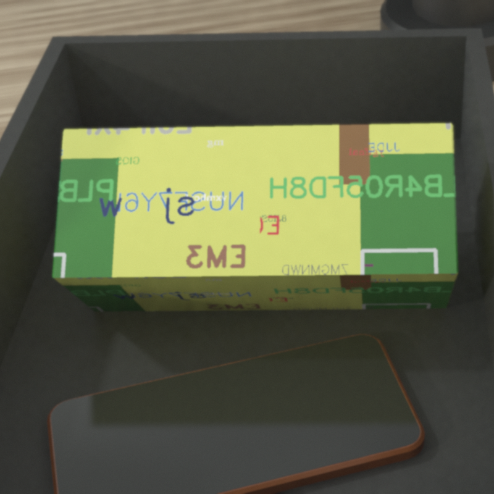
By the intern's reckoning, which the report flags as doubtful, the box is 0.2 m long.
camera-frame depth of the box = 0.47 m
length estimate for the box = 0.18 m
